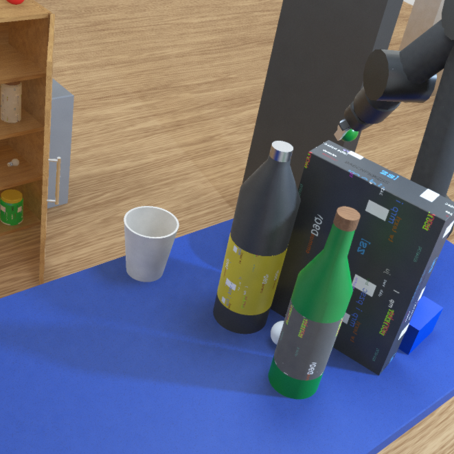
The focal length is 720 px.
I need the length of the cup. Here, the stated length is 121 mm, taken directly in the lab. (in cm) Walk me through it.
True span = 12.1 cm (given)
No estimate is needed, so the answer is 12.1 cm.
